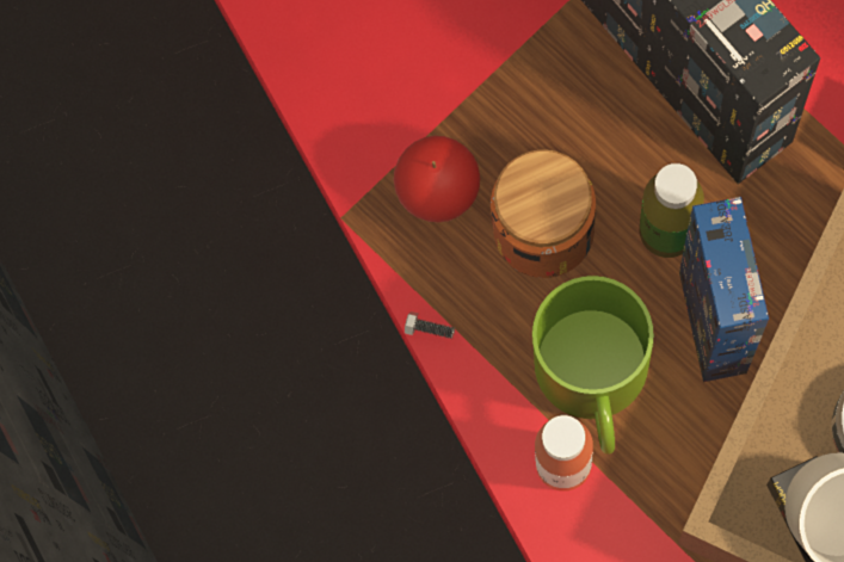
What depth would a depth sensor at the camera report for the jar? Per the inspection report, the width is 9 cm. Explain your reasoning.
Actual size ≈ 9.0 cm (given)
Edges: (492, 213), (595, 213)
Apparent size = 595 - 492 = 103 px
Focal length ≈ 2080 px
Distance = focal length * actual size / apparent size = 2080 * 9.0 / 103 = 181.7 cm
